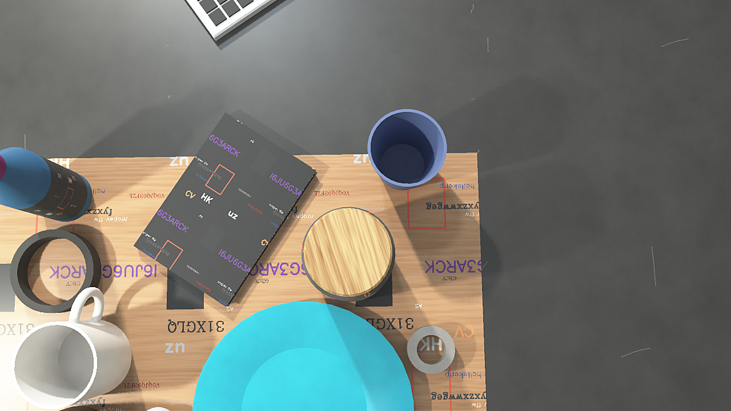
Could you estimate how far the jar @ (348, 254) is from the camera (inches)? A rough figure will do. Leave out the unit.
26
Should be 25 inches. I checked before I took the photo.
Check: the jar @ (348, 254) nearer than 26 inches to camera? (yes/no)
yes
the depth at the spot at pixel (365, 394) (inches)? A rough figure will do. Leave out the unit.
30
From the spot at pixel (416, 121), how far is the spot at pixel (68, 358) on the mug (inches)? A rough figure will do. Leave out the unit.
18
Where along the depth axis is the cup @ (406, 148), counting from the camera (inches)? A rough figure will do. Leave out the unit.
31
